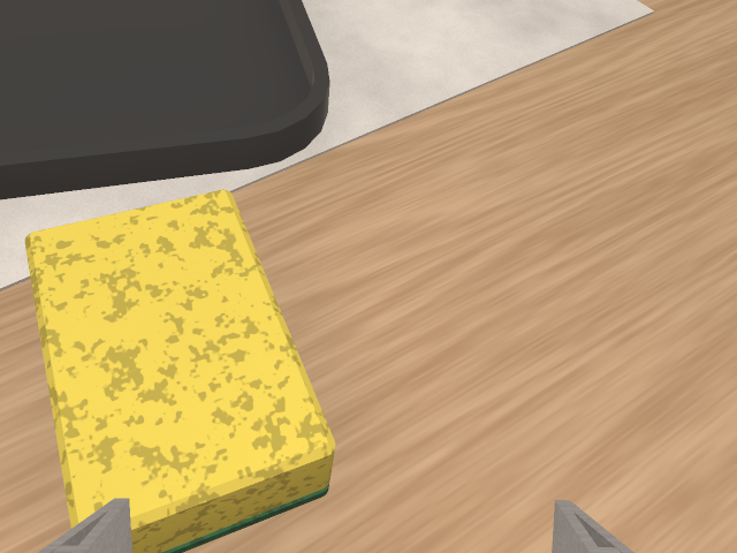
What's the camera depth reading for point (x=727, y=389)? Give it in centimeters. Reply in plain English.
Its depth is about 21.7 centimeters.
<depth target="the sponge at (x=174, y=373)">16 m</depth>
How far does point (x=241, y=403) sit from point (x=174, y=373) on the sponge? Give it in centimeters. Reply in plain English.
My estimate is 1.9 centimeters.
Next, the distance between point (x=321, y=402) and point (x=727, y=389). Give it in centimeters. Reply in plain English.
Approximately 13.7 centimeters.
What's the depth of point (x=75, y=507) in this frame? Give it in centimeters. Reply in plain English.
Point (x=75, y=507) sits about 14.1 centimeters away.
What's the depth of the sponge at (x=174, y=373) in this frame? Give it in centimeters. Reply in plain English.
Roughly 16.2 centimeters. The 16 m figure must have the wrong number or unit.
